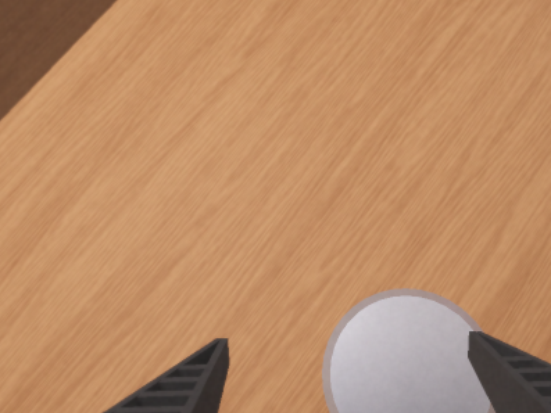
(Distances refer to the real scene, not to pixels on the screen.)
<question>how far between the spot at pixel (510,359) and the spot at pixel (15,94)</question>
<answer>164.7 cm.</answer>
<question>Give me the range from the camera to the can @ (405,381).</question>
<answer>19.5 cm.</answer>
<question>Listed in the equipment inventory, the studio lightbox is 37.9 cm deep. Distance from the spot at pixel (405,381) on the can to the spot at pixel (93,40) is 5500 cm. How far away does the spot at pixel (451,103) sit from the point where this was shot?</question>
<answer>35.4 cm.</answer>
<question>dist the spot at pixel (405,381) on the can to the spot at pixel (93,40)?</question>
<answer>Roughly 40.6 cm. The 5500 cm figure must have the wrong number or unit.</answer>
